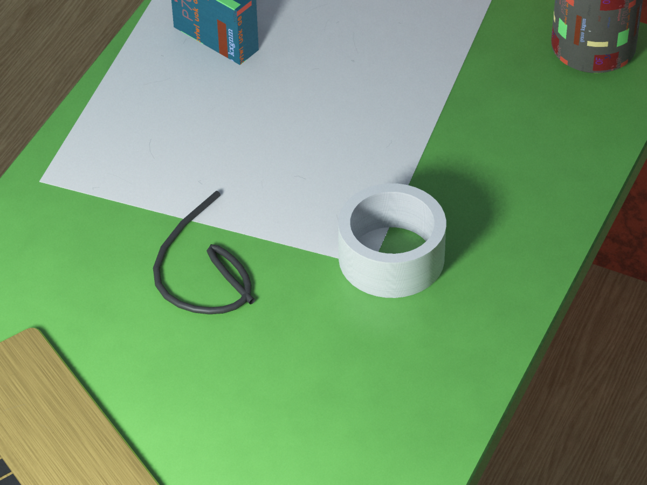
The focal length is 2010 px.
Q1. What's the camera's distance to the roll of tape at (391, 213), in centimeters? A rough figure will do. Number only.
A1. 186

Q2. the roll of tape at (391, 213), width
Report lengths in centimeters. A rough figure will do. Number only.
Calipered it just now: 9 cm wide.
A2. 9

